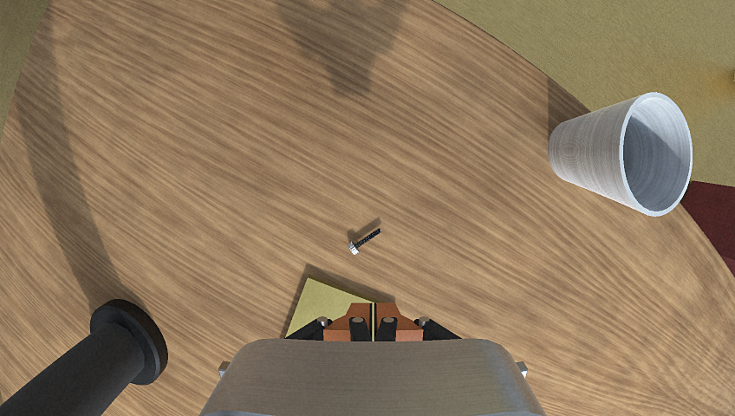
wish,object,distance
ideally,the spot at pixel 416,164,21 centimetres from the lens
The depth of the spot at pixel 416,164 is 25 centimetres.
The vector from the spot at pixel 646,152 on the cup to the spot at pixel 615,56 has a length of 133 centimetres.
